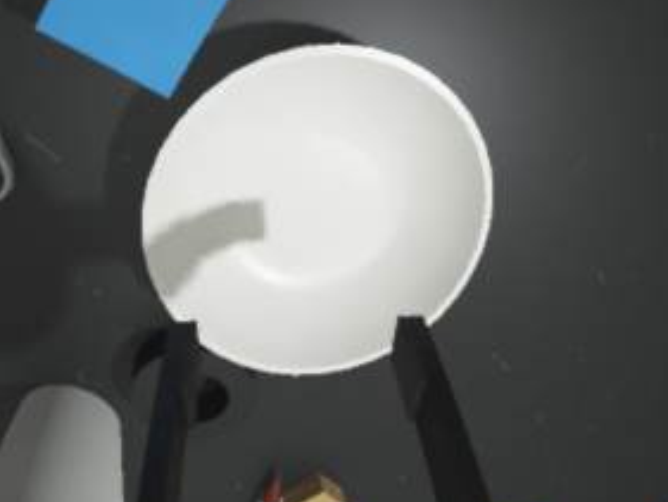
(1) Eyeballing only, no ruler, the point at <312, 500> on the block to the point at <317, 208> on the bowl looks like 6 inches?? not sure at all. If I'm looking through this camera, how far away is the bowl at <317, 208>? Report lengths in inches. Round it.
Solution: 8 inches
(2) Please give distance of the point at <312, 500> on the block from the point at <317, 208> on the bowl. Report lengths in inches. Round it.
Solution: 7 inches
